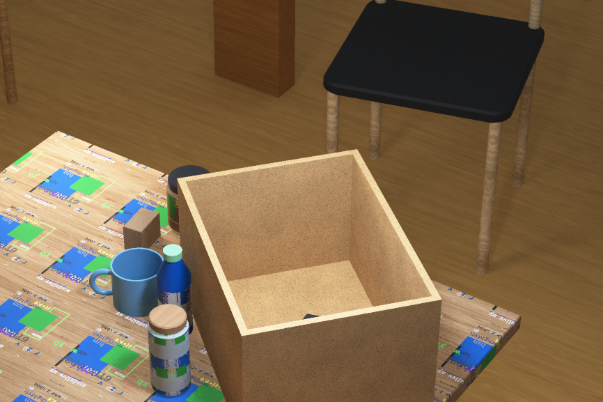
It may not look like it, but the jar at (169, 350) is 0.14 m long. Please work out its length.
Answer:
0.14 m.
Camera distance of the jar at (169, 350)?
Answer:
Approx. 2.45 m.
